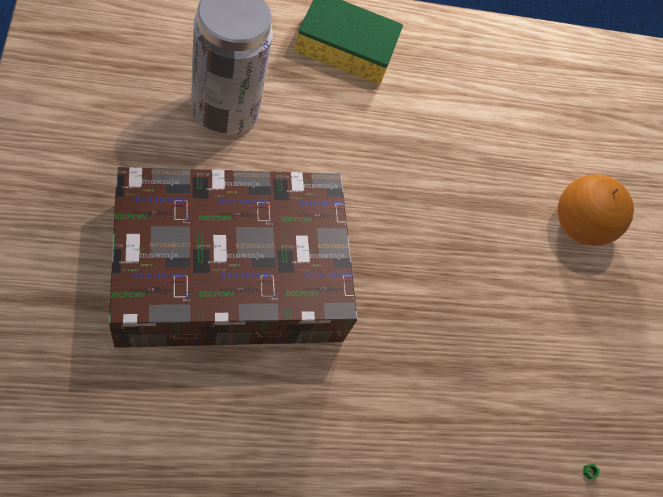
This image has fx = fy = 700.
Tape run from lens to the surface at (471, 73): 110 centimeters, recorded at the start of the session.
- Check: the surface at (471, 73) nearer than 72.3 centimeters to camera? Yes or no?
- no
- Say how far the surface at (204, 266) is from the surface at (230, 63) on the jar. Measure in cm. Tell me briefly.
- I get 24.2 centimeters.
